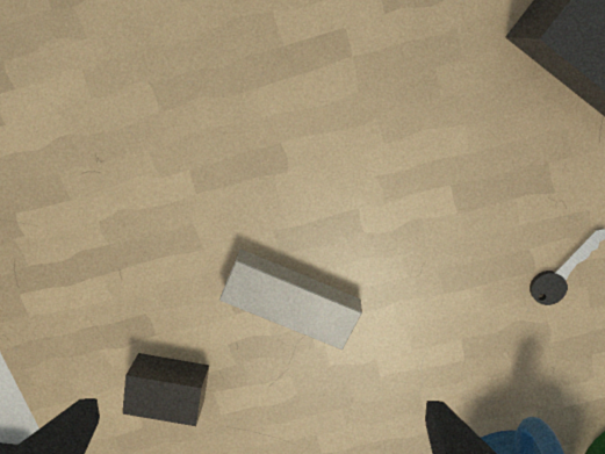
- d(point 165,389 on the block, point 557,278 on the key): 0.211 m
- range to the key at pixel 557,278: 0.297 m
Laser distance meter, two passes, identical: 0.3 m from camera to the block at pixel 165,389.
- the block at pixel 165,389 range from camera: 0.3 m
